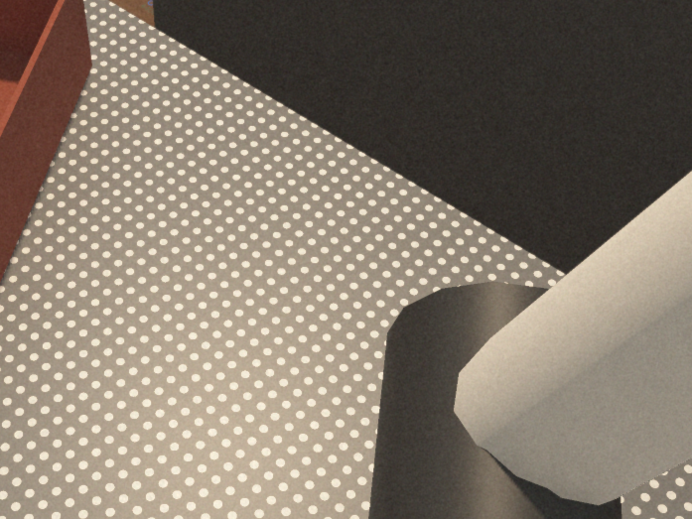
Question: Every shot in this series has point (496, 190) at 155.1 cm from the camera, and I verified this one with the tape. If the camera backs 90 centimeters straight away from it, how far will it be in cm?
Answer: 245.1 centimeters

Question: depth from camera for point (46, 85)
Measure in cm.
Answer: Approximately 80.1 centimeters

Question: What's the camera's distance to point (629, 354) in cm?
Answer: Approximately 34.3 centimeters

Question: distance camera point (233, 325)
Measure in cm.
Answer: Approximately 76.9 centimeters

